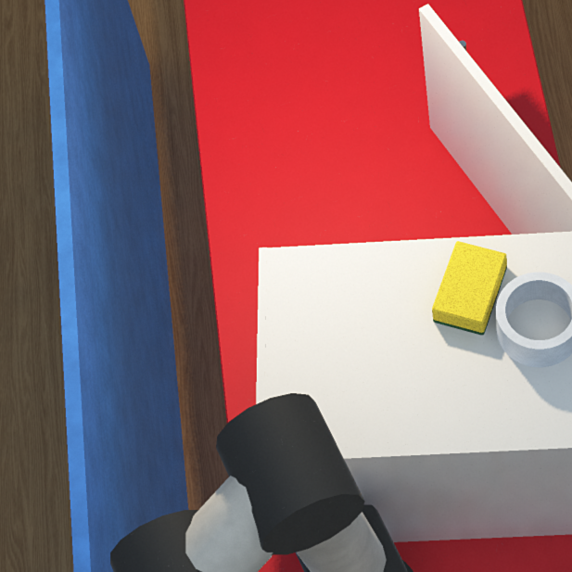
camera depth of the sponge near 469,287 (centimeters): 192
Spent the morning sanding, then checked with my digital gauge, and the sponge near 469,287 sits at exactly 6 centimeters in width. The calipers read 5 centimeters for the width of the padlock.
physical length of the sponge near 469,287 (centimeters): 9
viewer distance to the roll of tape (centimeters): 178
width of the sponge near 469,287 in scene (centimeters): 6
